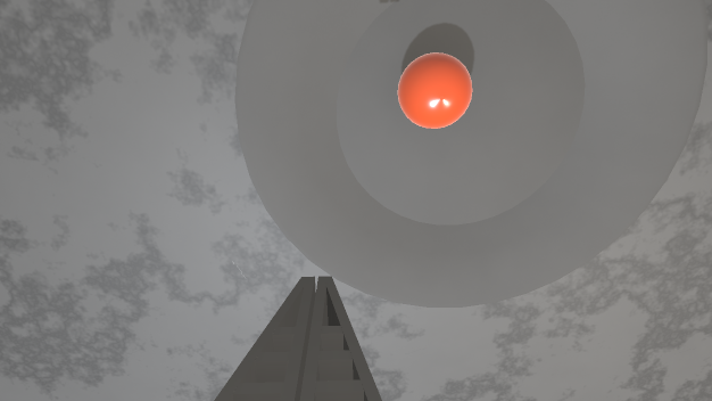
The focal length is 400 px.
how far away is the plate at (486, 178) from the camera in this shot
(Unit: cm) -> 26.2
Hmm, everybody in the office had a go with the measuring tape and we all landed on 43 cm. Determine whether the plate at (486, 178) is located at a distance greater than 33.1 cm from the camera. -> Yep.
